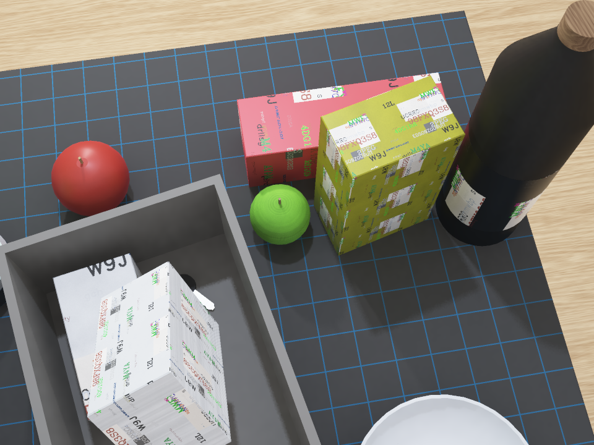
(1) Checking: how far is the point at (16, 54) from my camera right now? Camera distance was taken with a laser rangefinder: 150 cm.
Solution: It's 150 cm away.
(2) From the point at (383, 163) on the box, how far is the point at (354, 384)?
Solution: Straight line: 22.1 cm.
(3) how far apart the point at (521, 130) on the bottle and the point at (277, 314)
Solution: I get 29 cm.
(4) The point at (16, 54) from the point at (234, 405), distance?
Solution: Straight line: 108.6 cm.
